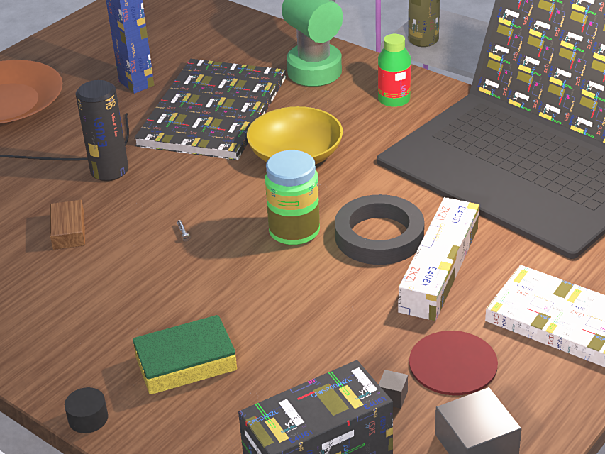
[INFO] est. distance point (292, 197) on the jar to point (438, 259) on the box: 193 mm
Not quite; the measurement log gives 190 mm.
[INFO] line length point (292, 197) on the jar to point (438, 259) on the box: 190 mm
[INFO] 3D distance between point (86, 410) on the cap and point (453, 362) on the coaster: 397 mm
